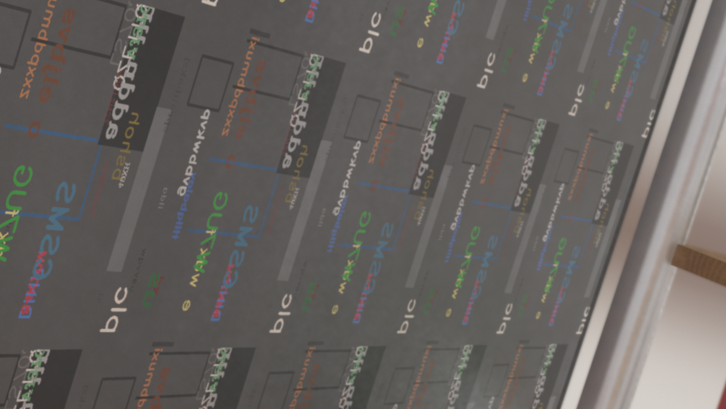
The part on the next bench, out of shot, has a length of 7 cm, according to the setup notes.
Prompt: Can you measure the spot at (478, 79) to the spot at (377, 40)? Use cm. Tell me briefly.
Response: Approximately 9.6 cm.

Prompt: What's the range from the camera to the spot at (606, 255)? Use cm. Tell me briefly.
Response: It's about 96.4 cm away.

